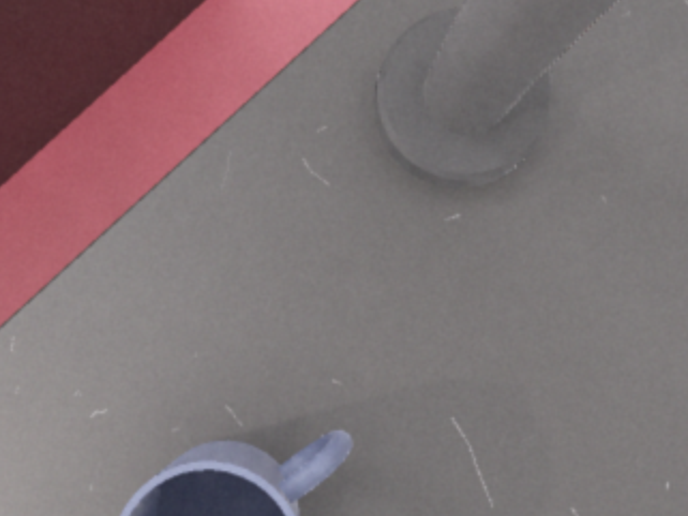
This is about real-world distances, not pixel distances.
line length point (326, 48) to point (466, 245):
12.9 cm.
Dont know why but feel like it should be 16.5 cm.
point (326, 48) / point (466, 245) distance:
12.9 cm.
